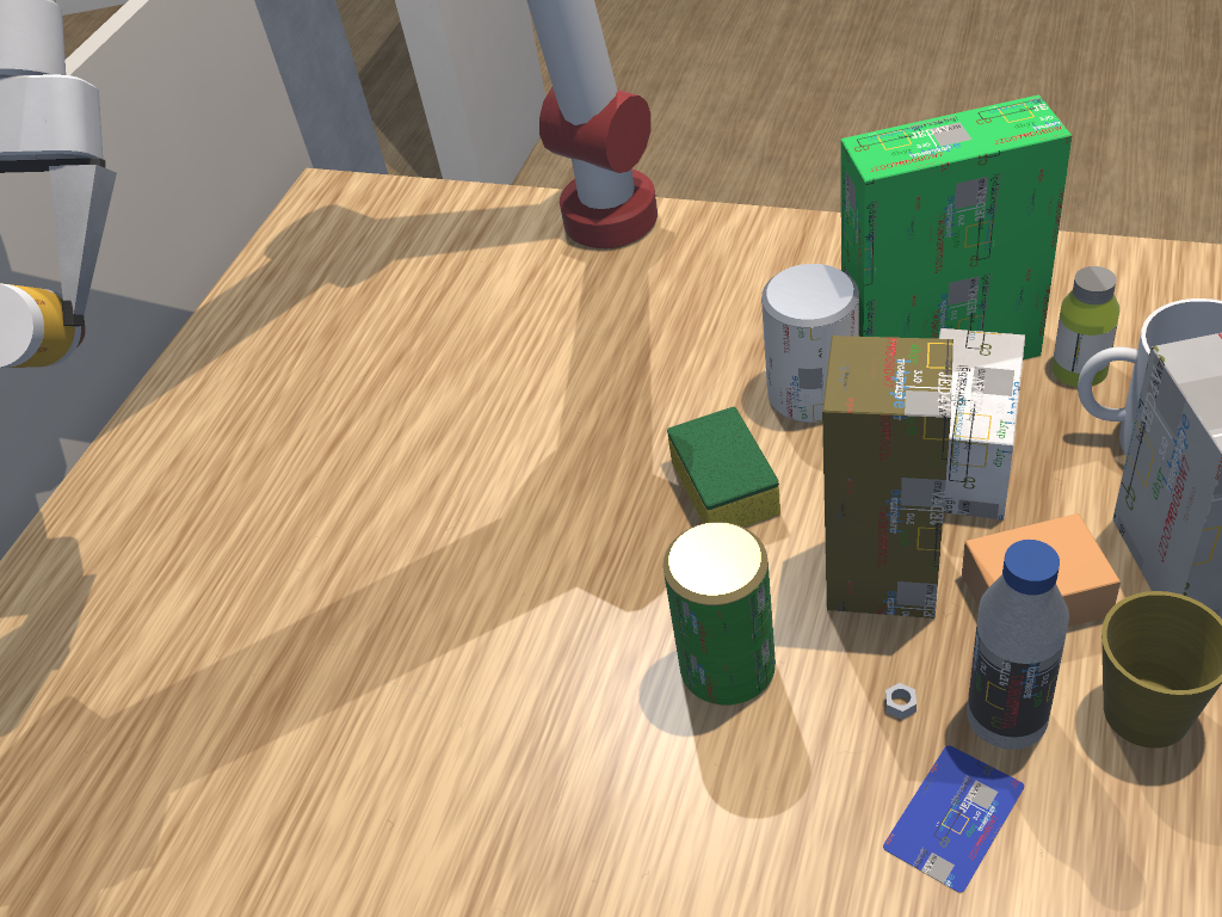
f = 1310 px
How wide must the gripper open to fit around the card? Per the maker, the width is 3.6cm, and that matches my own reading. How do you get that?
Physical span ≈ 3.6 cm (as stated)
There's nothing to calculate: the width is 3.6 cm.
